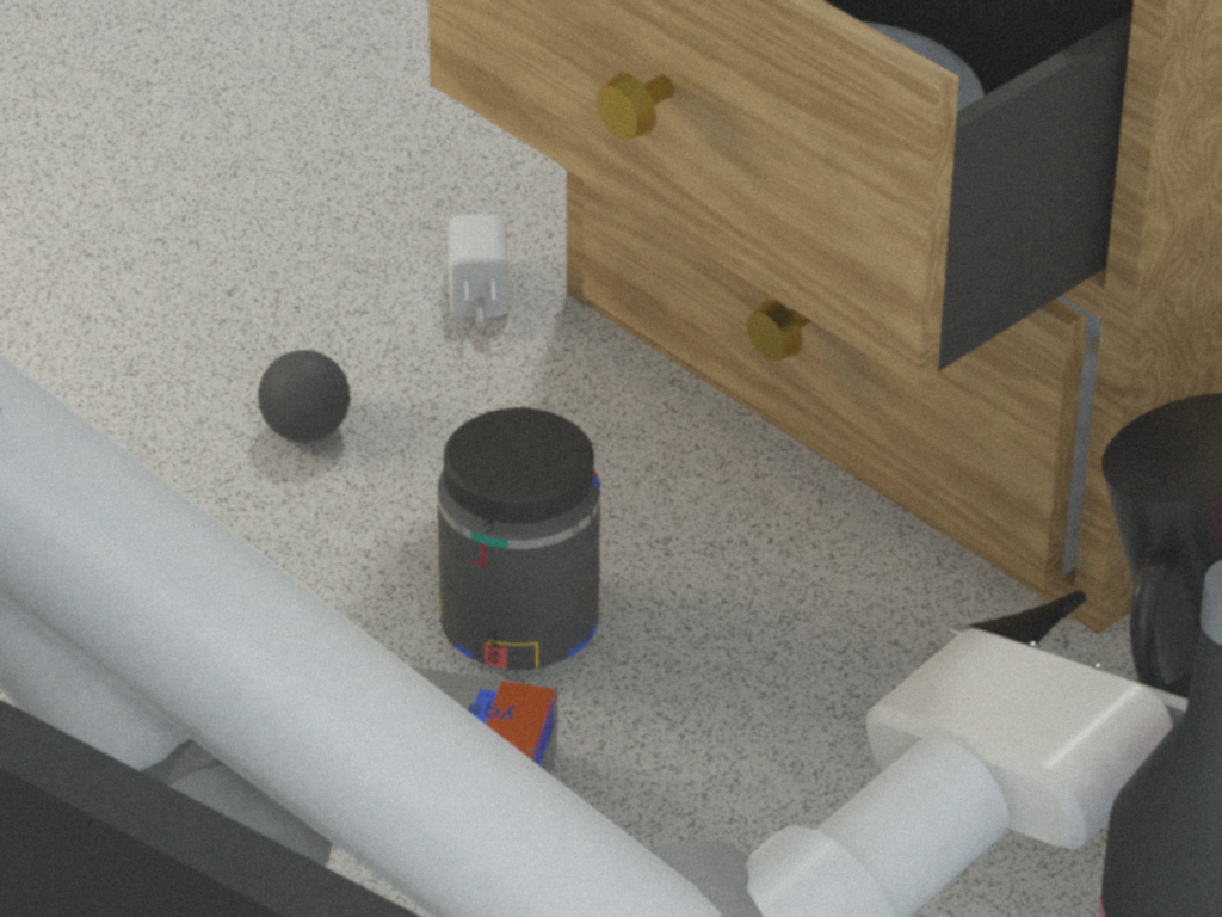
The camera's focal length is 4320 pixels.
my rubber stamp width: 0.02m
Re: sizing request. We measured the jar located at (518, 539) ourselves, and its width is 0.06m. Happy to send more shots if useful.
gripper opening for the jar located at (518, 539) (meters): 0.06
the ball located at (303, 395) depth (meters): 1.71
